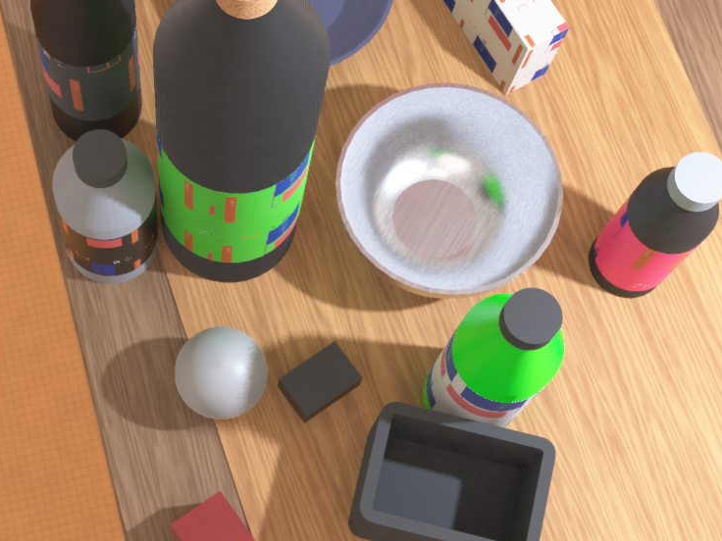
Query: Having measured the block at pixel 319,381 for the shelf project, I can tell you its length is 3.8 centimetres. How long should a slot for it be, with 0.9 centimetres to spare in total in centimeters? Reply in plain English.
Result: It works out to 4.7 centimetres.
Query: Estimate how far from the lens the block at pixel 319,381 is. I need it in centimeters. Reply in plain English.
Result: The distance from the camera to the block at pixel 319,381 is 75.3 centimetres.
